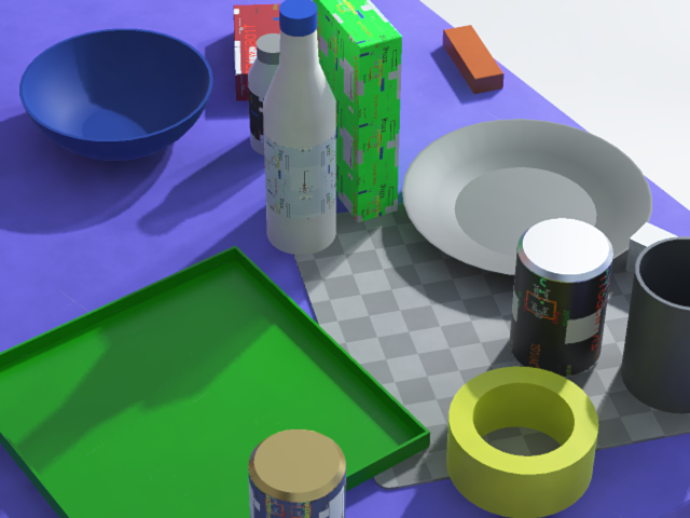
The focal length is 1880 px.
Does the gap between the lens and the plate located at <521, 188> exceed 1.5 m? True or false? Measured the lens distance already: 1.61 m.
True

